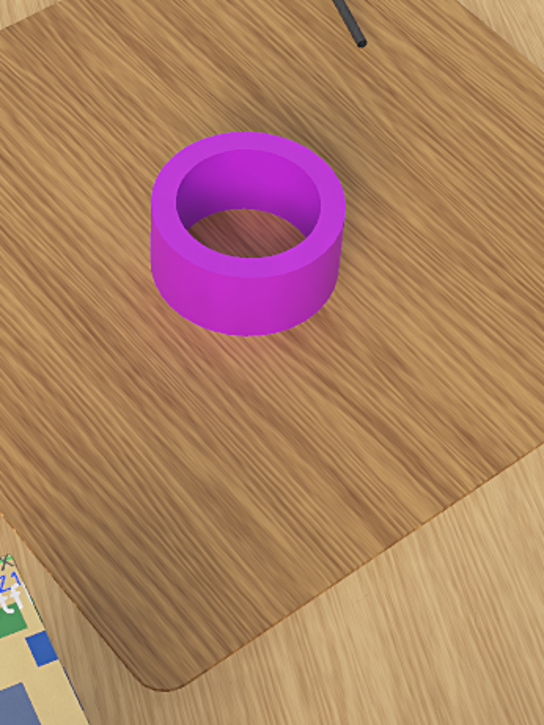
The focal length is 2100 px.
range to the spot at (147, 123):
46.8 inches
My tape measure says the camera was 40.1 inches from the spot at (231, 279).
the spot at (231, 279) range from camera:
40.1 inches
